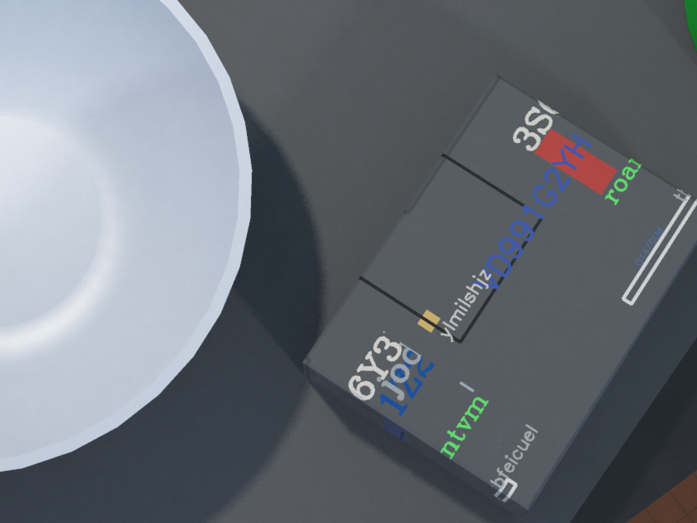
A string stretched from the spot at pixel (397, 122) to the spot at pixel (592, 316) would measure 78 millimetres.
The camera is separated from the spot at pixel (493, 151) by 450 millimetres.
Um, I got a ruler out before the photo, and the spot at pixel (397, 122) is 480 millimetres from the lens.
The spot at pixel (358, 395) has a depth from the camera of 438 millimetres.
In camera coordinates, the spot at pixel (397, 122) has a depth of 480 millimetres.
